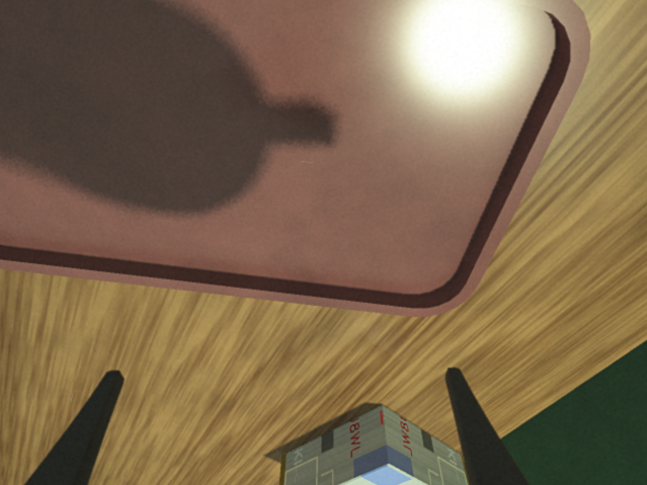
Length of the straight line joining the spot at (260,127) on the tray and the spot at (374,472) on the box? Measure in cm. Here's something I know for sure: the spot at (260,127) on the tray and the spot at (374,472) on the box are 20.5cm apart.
20.5cm.
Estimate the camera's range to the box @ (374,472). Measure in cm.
25.5cm.
